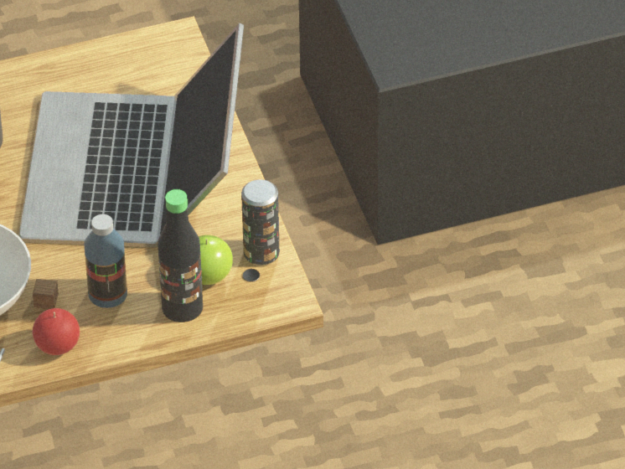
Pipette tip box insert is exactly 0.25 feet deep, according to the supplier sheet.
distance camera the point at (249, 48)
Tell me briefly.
Its depth is about 22.2 feet.

